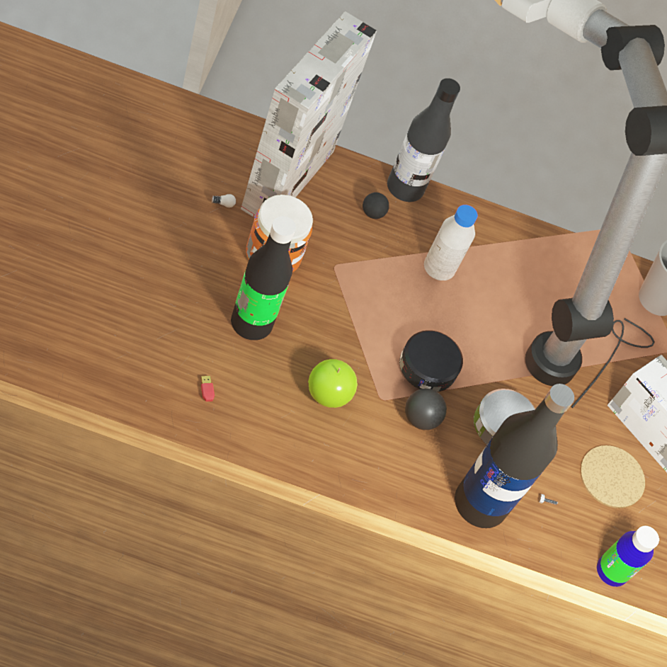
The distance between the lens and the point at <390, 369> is 1.9 m.
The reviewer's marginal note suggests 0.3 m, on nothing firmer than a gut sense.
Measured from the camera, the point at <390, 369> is 1.9 m away.
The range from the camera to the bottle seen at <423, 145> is 2 m.
